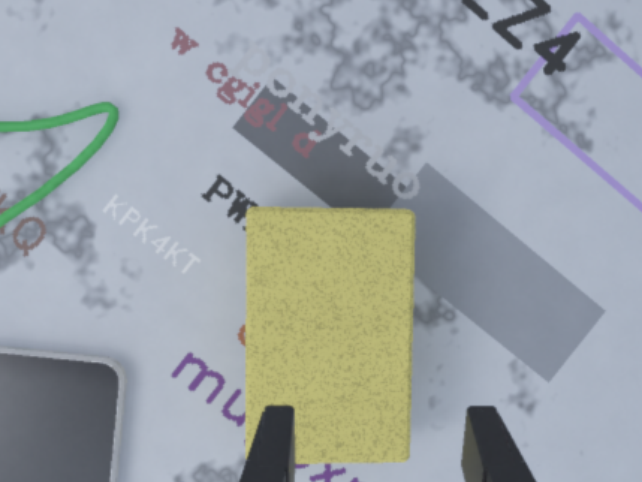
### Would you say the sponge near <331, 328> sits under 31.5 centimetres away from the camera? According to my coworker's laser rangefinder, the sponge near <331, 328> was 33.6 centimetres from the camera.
no

